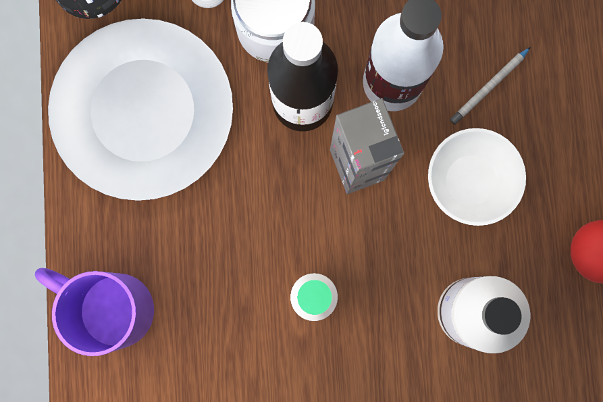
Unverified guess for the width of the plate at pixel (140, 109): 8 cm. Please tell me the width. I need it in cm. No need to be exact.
18 cm
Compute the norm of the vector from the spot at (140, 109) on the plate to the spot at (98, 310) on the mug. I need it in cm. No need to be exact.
20 cm
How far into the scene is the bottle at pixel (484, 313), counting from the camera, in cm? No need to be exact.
77 cm
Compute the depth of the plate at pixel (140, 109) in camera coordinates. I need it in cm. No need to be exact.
94 cm
